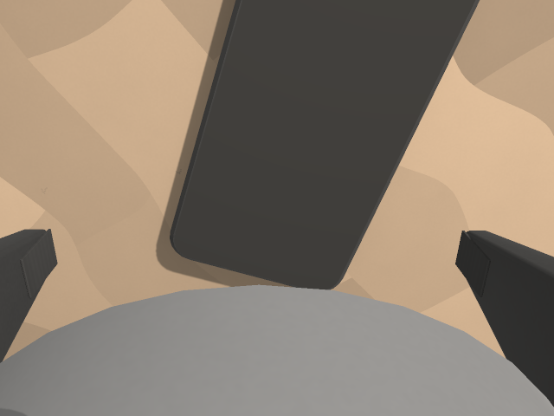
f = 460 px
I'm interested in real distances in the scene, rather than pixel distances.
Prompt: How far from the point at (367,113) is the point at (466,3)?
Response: 0.04 metres

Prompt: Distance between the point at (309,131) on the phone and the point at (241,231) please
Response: 0.04 metres

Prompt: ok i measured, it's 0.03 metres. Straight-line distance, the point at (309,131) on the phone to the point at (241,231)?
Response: 0.03 metres

